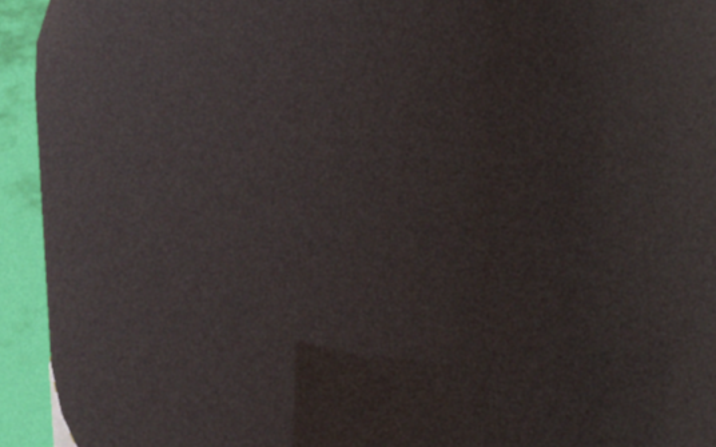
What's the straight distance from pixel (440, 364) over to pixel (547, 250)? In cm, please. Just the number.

1.3

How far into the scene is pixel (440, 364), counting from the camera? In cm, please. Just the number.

22

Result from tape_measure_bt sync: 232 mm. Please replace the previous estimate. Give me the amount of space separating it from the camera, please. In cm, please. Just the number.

23.2

